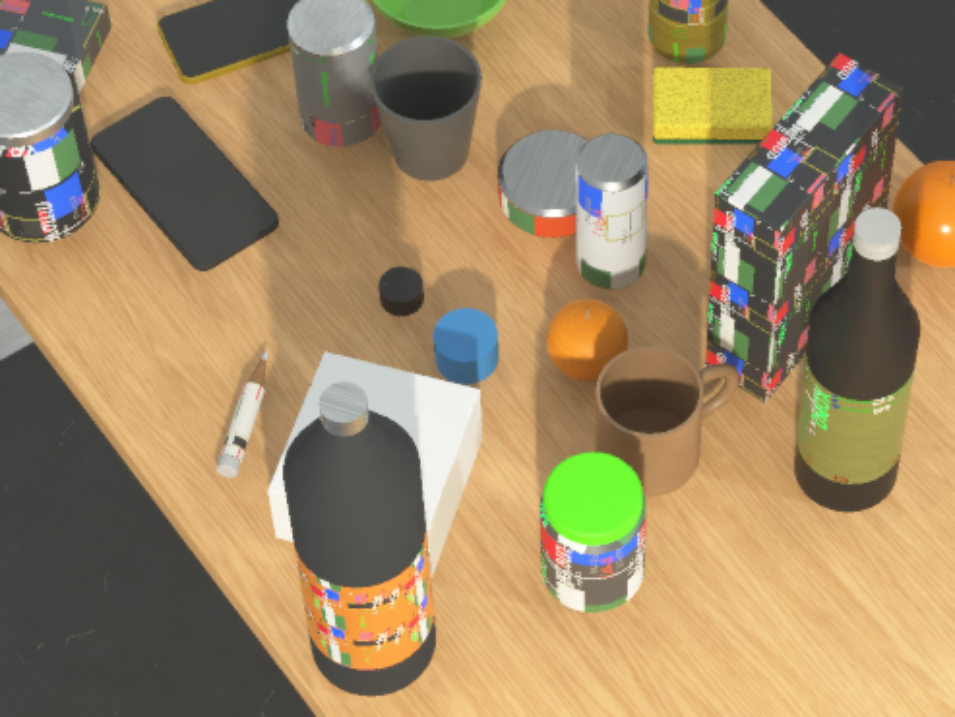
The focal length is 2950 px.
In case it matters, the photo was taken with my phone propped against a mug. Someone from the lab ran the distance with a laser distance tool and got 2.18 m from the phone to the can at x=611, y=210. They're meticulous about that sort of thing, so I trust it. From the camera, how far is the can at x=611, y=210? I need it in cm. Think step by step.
Depth = 218.0 cm (your figure)
So the depth is 218.0 cm.
